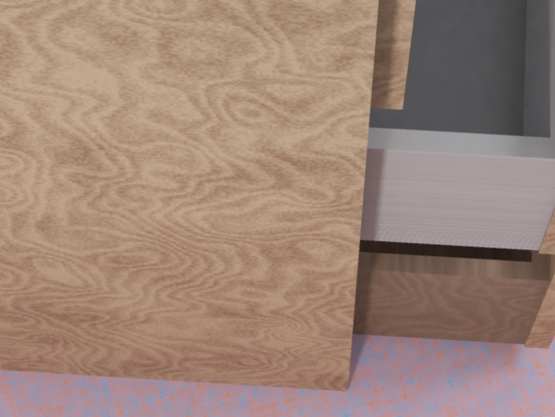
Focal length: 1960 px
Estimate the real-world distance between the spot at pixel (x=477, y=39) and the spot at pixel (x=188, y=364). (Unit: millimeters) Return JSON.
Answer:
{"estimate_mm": 217}
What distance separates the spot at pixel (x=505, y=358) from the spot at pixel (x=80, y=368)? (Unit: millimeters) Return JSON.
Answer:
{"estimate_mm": 210}
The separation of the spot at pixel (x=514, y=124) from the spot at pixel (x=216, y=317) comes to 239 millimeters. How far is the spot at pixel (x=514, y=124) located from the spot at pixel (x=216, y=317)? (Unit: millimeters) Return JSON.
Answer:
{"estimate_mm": 239}
